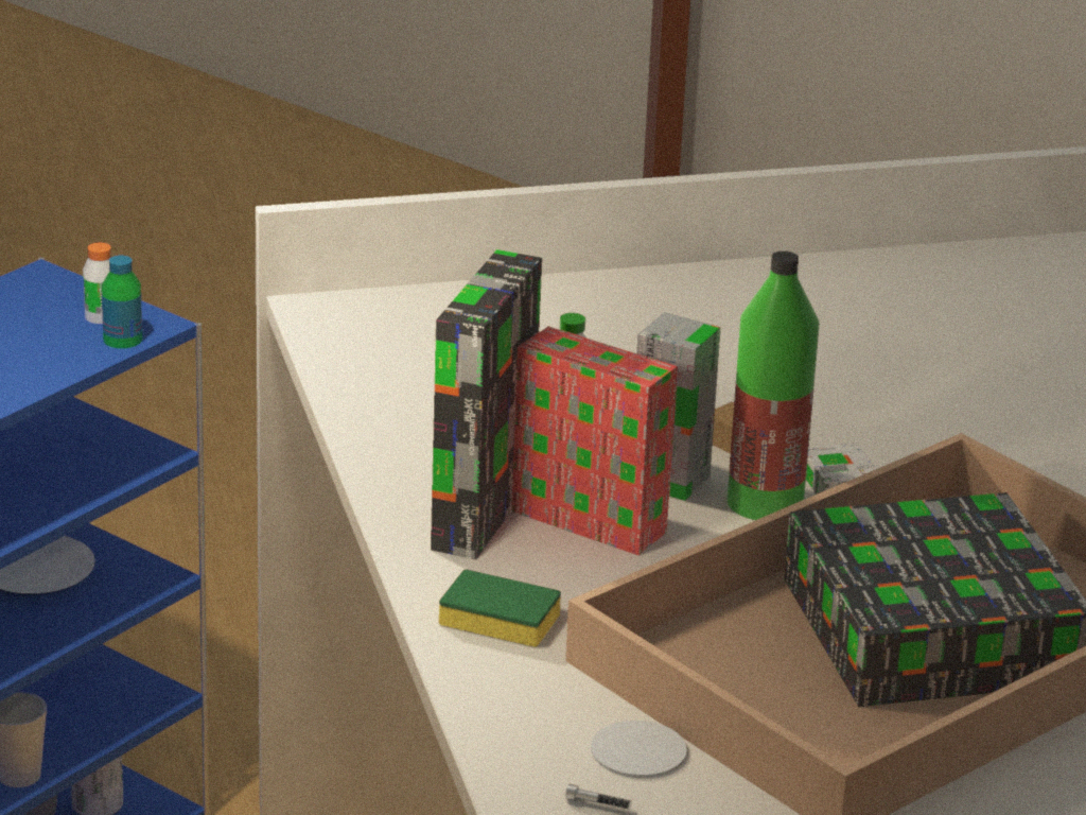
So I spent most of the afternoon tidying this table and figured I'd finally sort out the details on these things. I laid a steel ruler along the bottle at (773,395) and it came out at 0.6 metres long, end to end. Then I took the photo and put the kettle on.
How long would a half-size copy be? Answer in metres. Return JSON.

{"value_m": 0.3}

